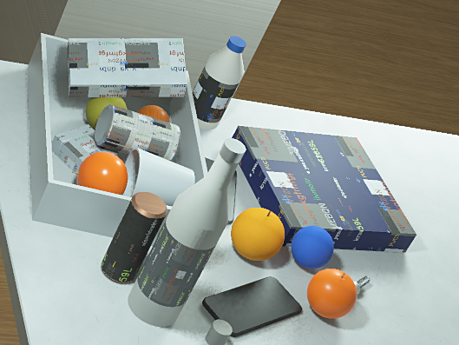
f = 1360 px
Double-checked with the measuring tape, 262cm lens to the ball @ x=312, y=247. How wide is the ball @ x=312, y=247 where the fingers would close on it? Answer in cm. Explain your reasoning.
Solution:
Distance from the camera ≈ 262.0 cm (as stated)
Endpoints: (291, 247), (333, 247)
Apparent span = 333 - 291 = 42 px
True span = distance from the camera · apparent span / focal length = 262.0 · 42 / 1360 = 8.1 cm
